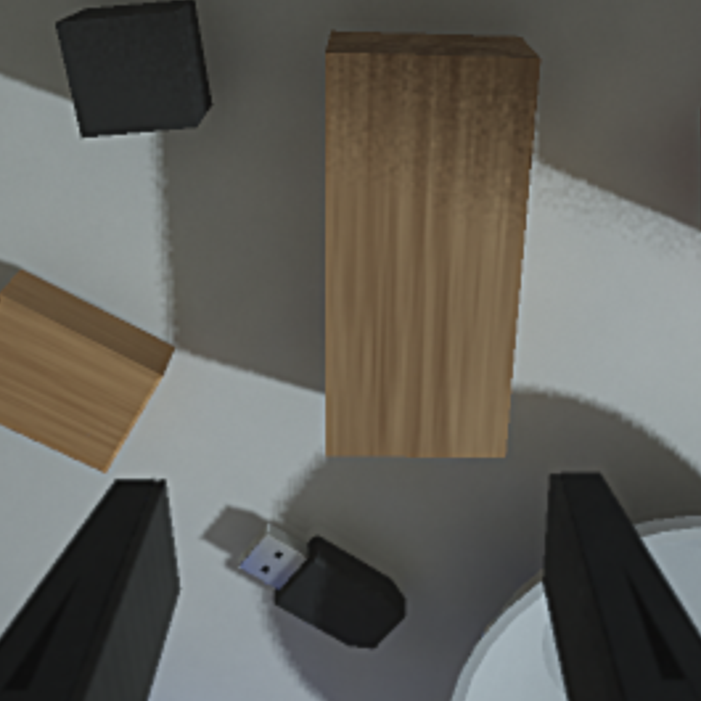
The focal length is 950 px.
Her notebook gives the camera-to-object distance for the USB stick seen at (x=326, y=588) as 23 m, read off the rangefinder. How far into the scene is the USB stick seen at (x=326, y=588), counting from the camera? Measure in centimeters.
It looks closer to 23 cm, so I'd double-check that 23 m.
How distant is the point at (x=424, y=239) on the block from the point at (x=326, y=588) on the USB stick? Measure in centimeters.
They're about 10 cm apart.
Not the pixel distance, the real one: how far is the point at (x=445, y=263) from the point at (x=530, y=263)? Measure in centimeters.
Looks like 3 cm.
